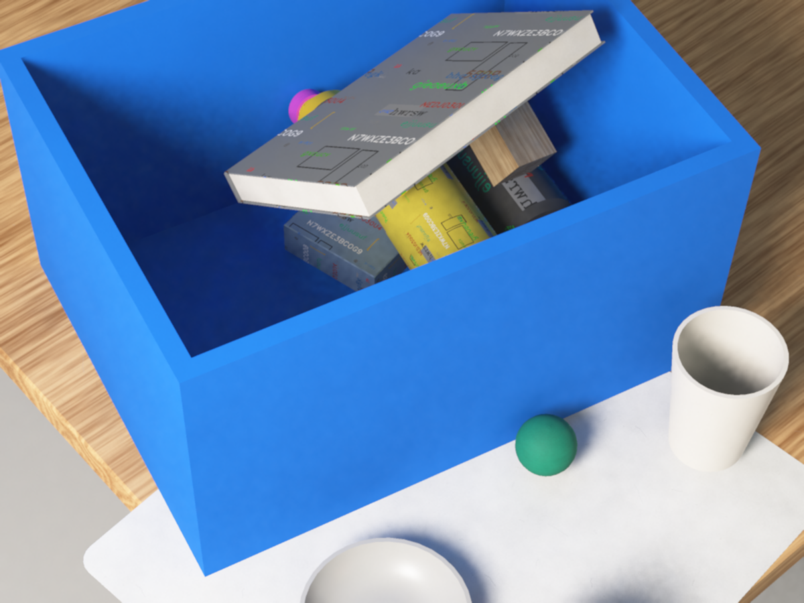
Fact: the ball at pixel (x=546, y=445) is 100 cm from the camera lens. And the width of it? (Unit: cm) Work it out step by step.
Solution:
Depth ≈ 100.0 cm, as given
Edge pixels: (514, 445), (577, 445)
Span in pixels = 577 − 514 = 63 px
Focal length ≈ 1800 px
Physical span = depth × span in pixels / focal length = 100.0 × 63 / 1800 = 3.5 cm
